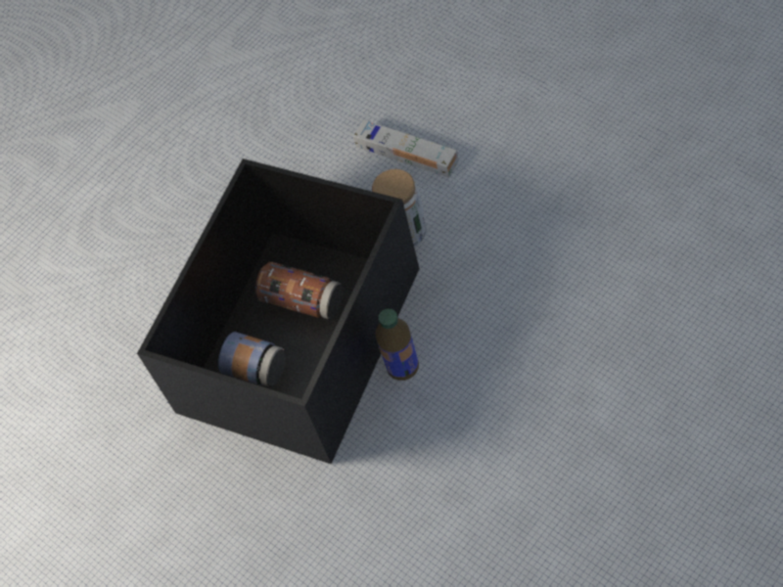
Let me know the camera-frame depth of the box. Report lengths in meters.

Estimated at 2.56 metres.

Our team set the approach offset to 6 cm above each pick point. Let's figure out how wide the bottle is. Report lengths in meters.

I'd say 0.06 metres.

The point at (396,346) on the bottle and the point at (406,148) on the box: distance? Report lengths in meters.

It comes to 0.47 metres.

